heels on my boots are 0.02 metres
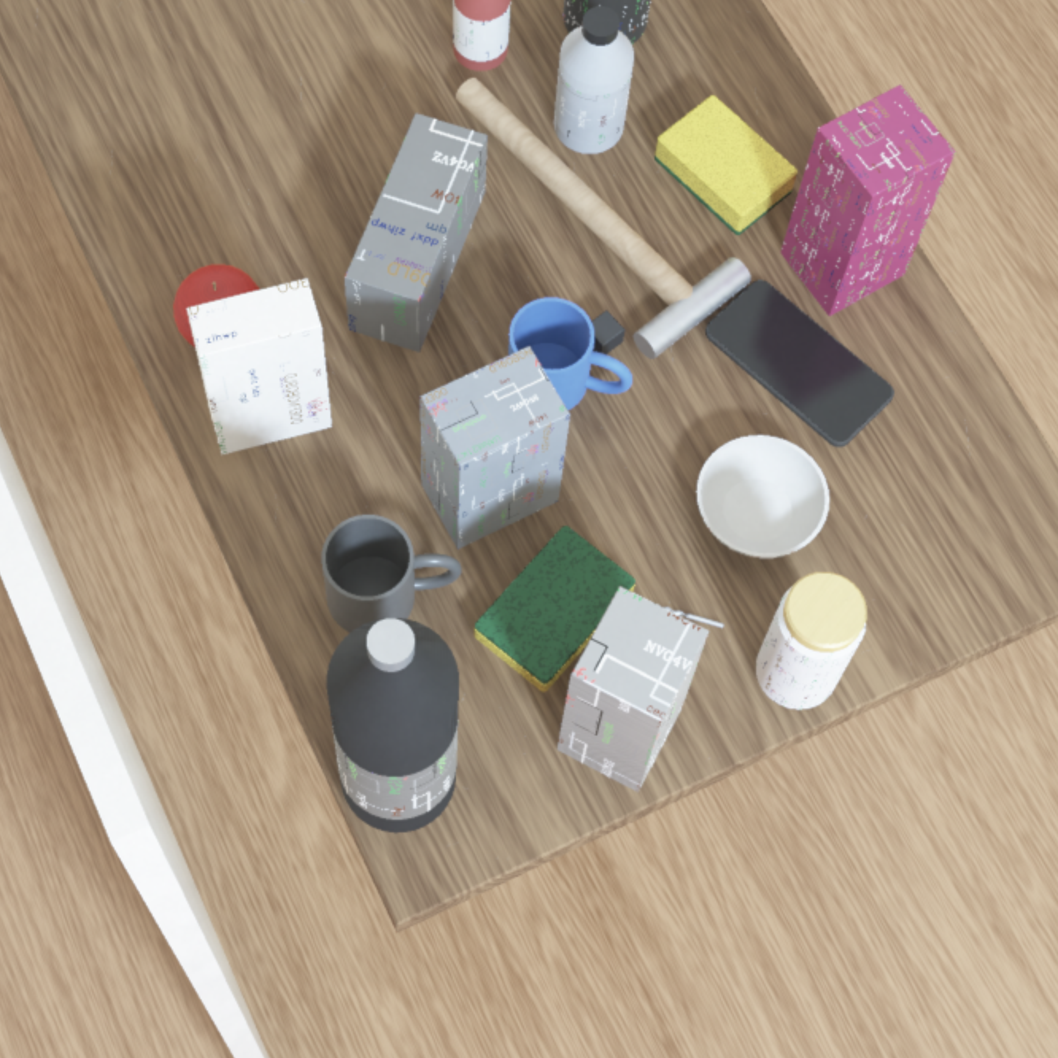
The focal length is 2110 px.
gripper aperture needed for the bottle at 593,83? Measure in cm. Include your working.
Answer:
Distance from the camera ≈ 175.4 cm
Edges: (559, 74), (629, 85)
Span in pixels = √((629 - 559)² + (85 - 74)²) = 71 px
True span = distance from the camera × span in pixels / focal length = 175.4 × 71 / 2110 = 5.9 cm
